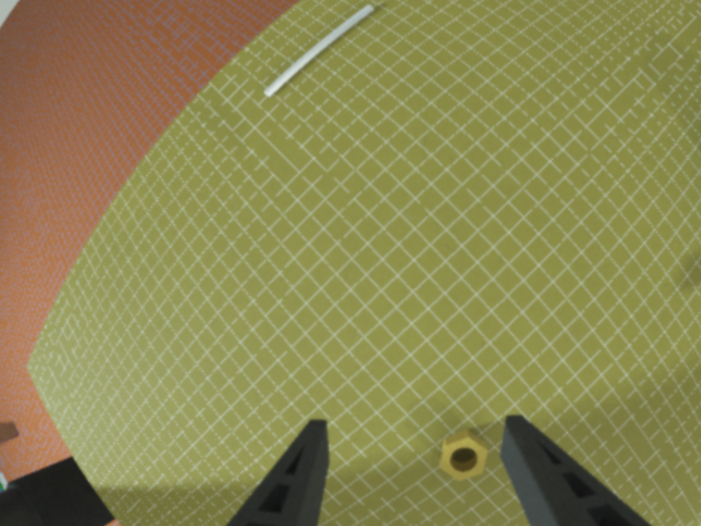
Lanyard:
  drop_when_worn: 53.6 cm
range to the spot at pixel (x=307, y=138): 18 cm
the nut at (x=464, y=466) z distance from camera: 14.5 cm
